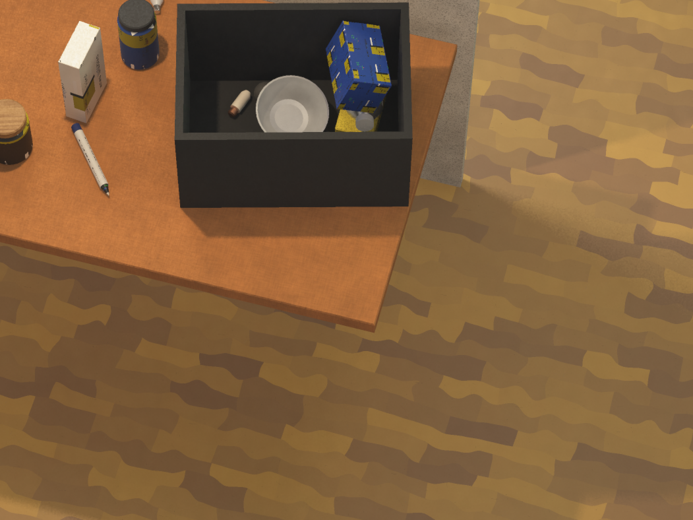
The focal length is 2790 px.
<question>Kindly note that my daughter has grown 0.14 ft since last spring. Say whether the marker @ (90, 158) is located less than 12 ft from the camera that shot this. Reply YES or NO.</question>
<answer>NO</answer>
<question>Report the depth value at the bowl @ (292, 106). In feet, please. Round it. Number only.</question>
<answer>15</answer>
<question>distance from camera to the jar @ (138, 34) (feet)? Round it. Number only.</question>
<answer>15</answer>
